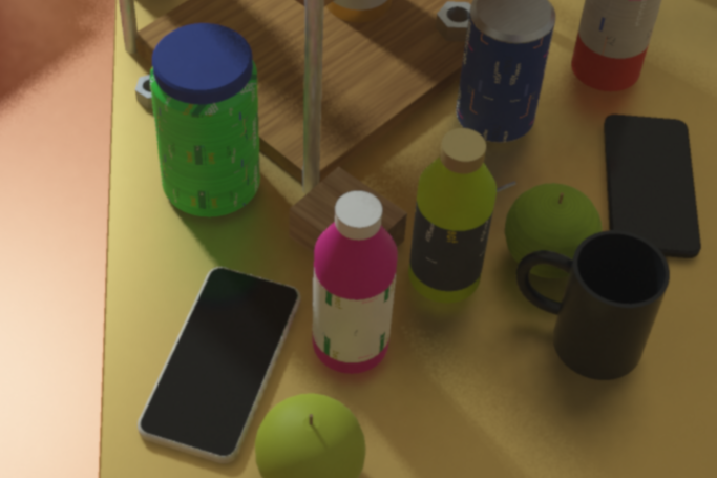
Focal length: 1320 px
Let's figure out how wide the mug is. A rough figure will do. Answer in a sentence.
I'd estimate 9 cm.
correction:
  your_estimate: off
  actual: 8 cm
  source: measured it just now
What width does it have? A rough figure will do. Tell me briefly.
8 cm
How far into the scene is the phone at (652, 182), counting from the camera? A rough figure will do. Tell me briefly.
Depth: 90 cm.
